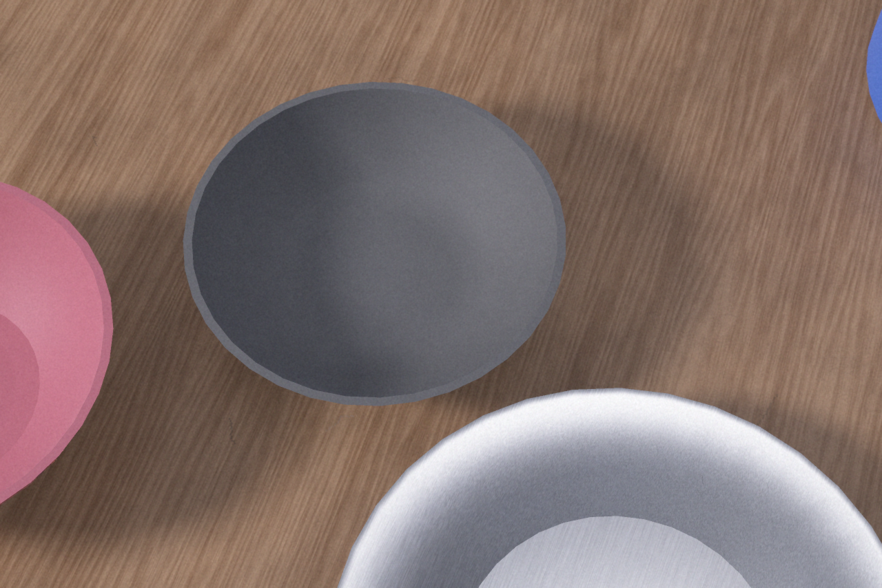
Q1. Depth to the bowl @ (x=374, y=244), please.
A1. 548 mm

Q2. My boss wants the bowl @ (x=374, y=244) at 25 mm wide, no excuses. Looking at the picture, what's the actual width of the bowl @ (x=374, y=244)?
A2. 130 mm

